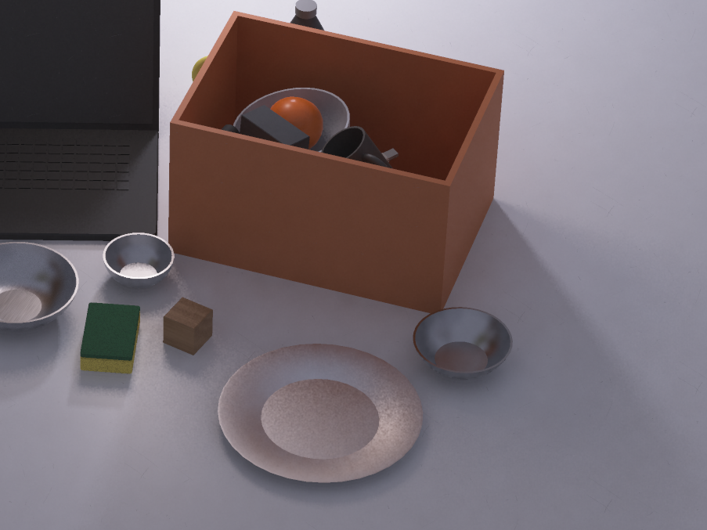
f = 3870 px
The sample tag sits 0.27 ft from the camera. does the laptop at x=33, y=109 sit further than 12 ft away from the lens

yes

